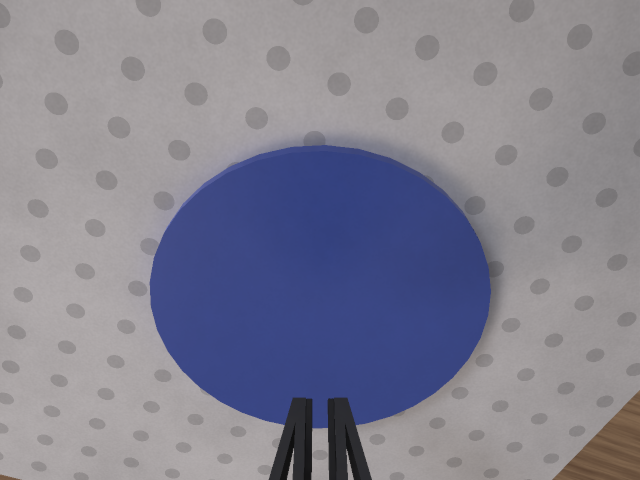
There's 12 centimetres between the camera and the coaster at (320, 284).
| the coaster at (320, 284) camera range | 12 centimetres |
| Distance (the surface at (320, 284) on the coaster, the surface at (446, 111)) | 4.5 centimetres |
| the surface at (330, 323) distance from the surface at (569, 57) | 7.3 centimetres |
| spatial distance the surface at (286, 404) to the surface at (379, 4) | 9.6 centimetres |
